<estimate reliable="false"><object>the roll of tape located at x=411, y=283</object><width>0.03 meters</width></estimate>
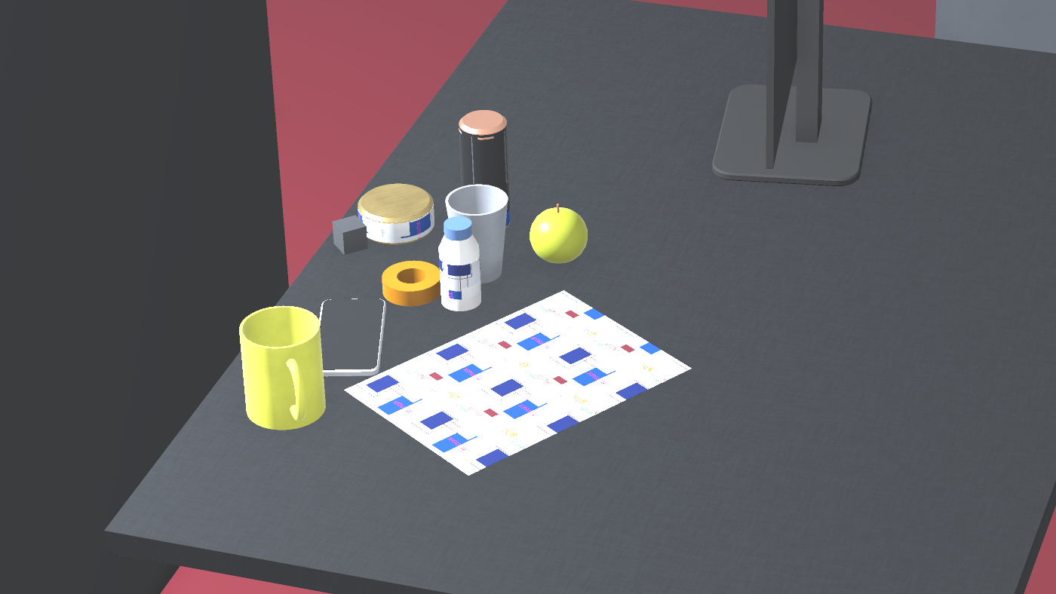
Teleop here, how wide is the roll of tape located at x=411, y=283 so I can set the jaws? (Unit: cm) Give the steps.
Depth ≈ 368.8 cm
Endpoints: (383, 285), (440, 281)
Span in pixels = √((440 - 383)² + (285 - 281)²) = 57 px
Focal length ≈ 3410 px
True span = depth × span in pixels / focal length = 368.8 × 57 / 3410 = 6.2 cm
